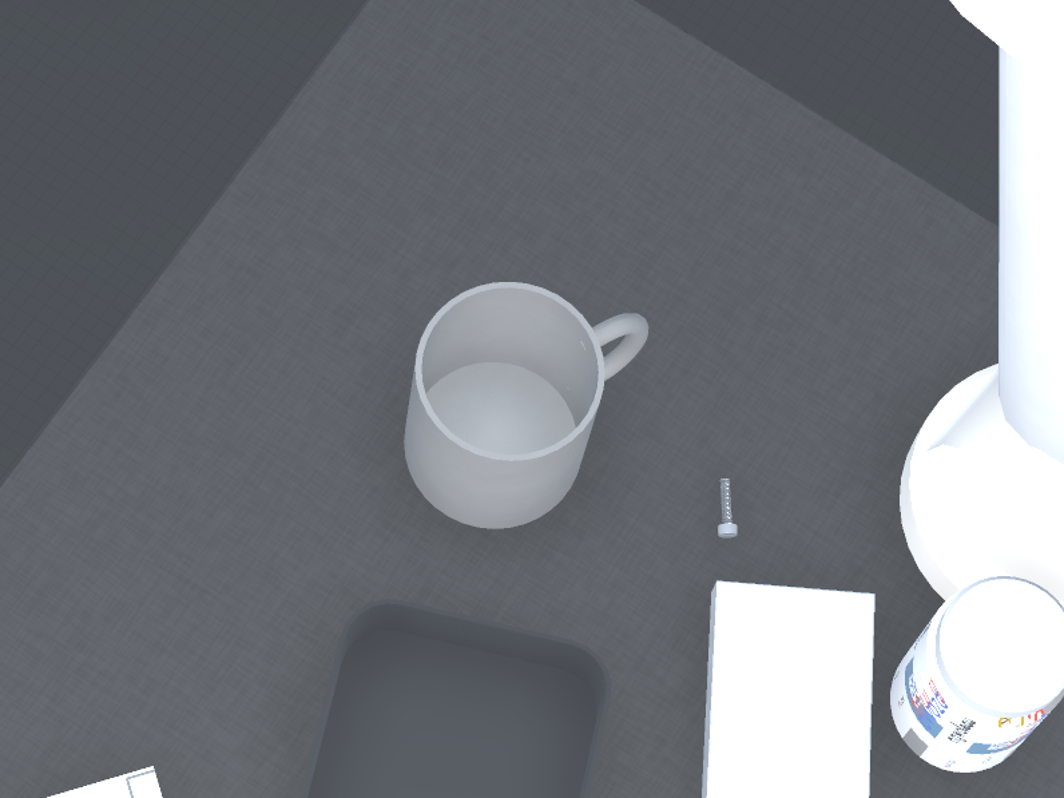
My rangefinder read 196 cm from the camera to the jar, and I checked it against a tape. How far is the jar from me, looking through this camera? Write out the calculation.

Distance = 196.0 cm (your figure)
So the depth is 196.0 cm.
